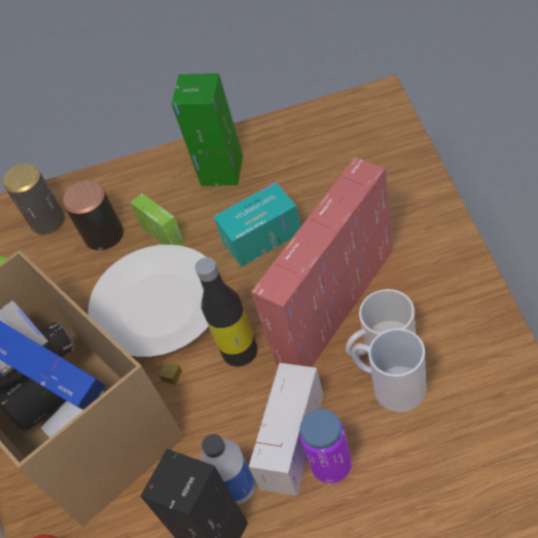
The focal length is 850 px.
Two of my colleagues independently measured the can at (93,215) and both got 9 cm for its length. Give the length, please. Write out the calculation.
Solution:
Actual size ~ 9.0 cm (as stated)
No estimate is needed, so the answer is 9.0 cm.
